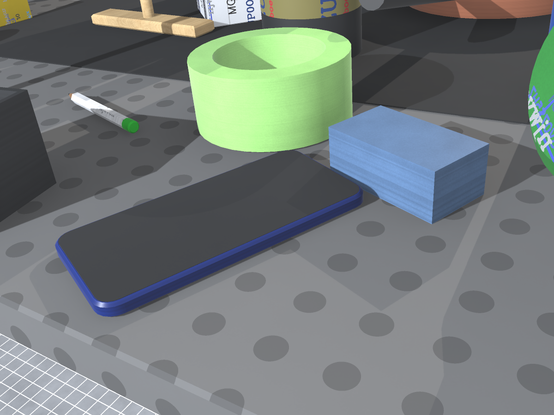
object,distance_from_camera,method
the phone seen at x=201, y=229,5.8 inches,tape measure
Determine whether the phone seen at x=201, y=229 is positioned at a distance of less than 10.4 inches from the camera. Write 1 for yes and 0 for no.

1

